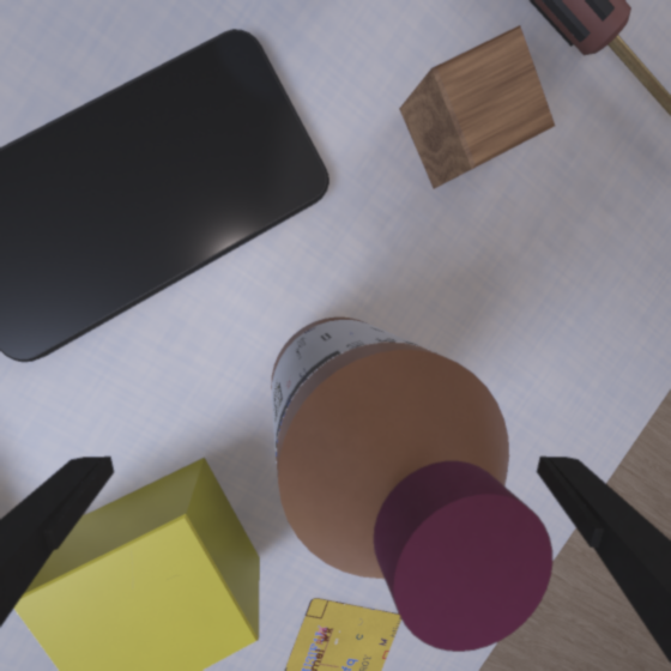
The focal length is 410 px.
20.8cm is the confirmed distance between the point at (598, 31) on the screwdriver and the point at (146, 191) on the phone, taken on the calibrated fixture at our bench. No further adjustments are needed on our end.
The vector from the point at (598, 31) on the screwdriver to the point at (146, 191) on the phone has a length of 20.8cm.
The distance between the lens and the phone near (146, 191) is 16.6cm.
